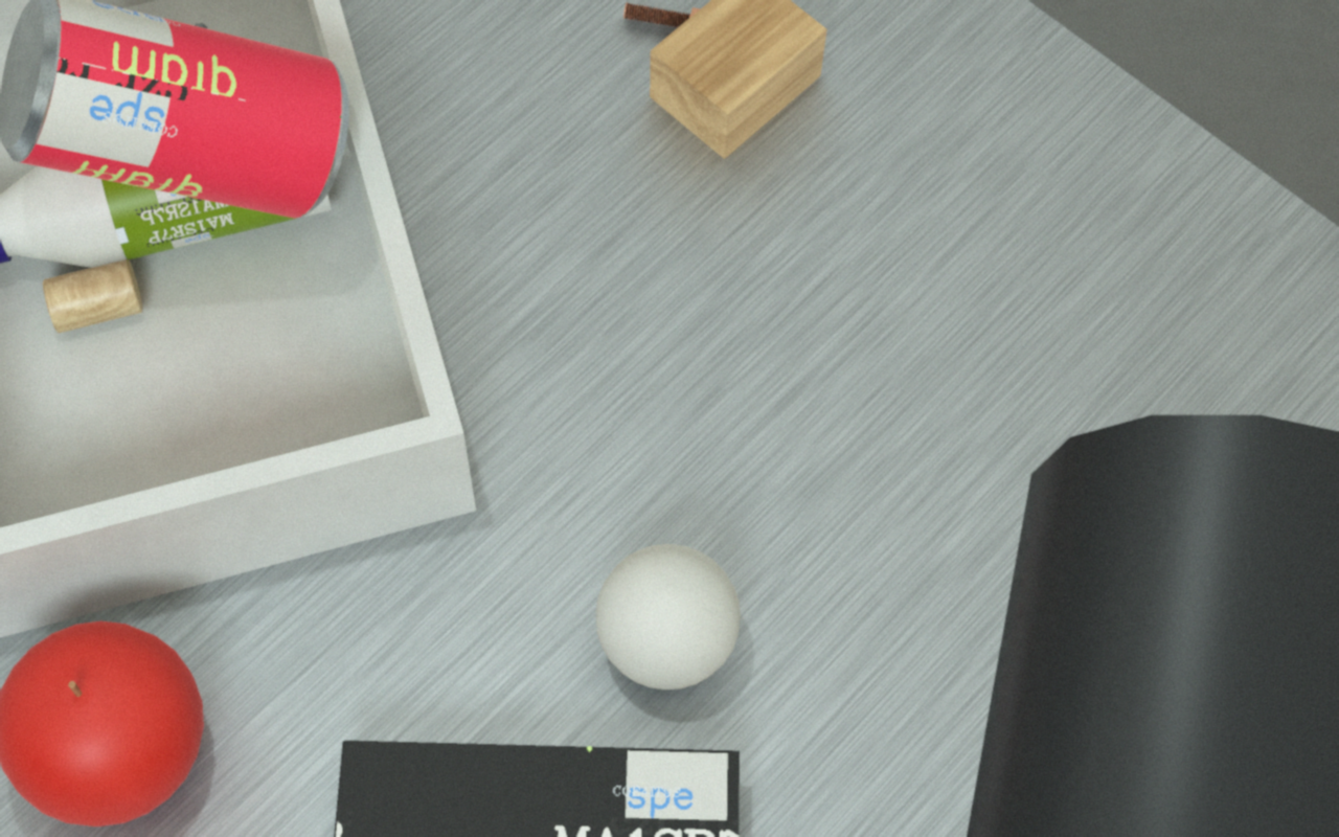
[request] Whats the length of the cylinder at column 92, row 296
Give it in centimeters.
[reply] 3.8
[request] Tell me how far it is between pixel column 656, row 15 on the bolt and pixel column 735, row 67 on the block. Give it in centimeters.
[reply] 6.5
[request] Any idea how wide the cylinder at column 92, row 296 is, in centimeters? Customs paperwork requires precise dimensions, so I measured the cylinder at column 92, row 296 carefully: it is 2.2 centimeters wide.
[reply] 2.2
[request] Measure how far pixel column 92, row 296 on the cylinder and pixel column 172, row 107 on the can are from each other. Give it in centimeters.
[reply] 11.9
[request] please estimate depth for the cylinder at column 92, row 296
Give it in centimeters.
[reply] 85.9
